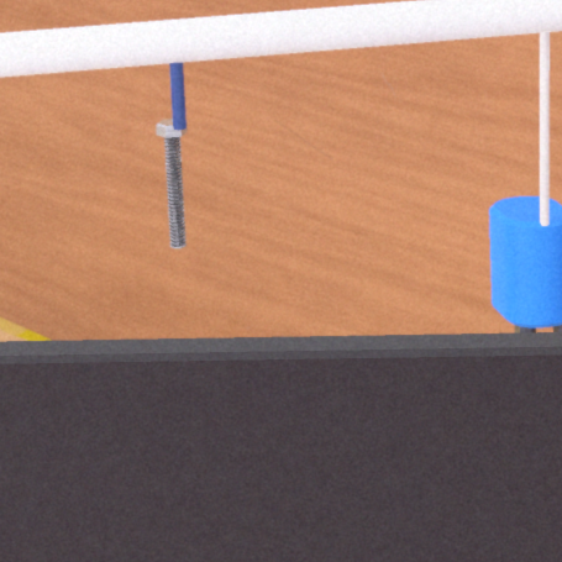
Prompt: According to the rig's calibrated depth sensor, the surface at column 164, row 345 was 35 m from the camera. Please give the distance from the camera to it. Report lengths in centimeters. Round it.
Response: It looks closer to 35 cm, so I'd double-check that 35 m.

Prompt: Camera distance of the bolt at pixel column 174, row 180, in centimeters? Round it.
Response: 63 cm

